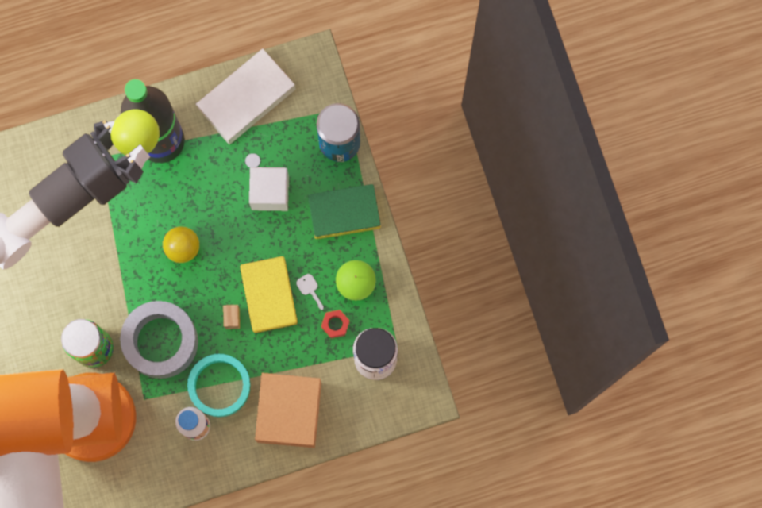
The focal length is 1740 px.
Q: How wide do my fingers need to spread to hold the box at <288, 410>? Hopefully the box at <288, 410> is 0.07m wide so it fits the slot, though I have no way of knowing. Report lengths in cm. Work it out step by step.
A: Depth: about 264.5 cm
Edges: (259, 407), (317, 413)
Size in pixels = sqrt((317 - 259)^2 + (413 - 407)^2) = 58 px
Physical size = depth * size in pixels / focal length = 264.5 * 58 / 1740 = 8.8 cm
